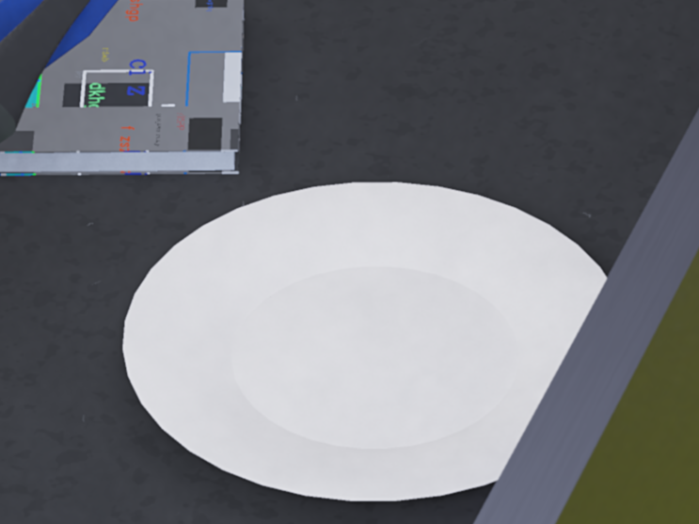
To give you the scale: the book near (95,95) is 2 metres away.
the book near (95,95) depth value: 2 metres
